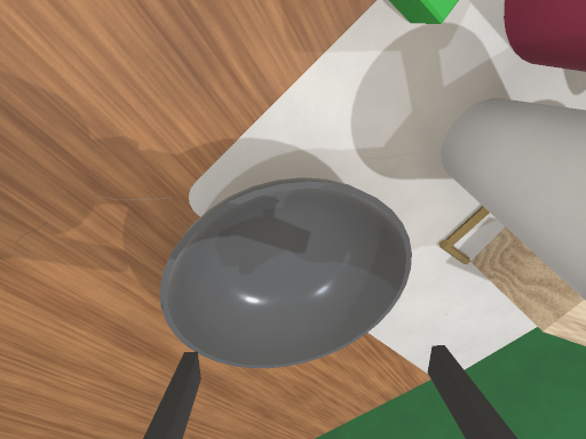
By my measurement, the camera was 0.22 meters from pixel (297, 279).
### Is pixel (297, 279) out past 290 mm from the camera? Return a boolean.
false

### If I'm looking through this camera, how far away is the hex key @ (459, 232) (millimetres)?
around 228 mm

